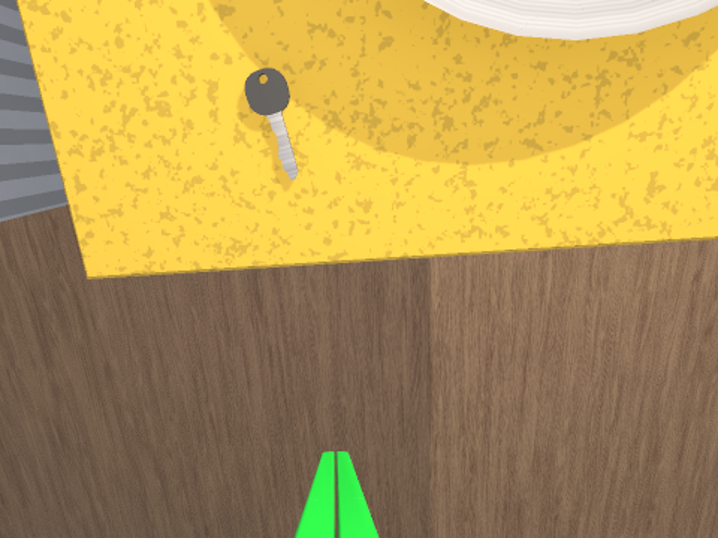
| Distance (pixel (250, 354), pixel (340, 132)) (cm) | 88.9 |
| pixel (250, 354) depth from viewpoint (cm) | 100.6 |
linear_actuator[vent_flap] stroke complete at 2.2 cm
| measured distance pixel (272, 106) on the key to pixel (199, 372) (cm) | 95.3 |
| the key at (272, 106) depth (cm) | 18.6 |
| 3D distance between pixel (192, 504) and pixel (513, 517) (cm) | 85.9 |
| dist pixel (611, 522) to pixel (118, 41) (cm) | 149.1 |
